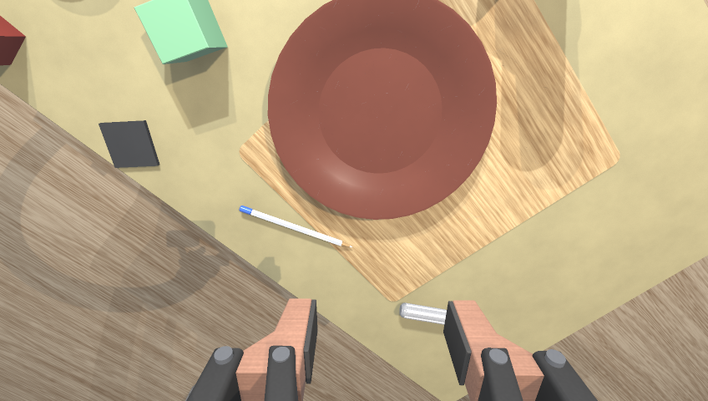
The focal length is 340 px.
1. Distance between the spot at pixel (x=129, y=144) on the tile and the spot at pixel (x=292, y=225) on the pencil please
approximately 0.202 m
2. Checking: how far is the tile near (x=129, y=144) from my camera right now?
approximately 0.377 m
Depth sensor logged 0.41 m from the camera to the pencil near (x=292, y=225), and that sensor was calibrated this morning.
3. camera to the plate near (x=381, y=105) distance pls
approximately 0.35 m
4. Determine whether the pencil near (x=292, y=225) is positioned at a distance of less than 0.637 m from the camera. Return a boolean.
true
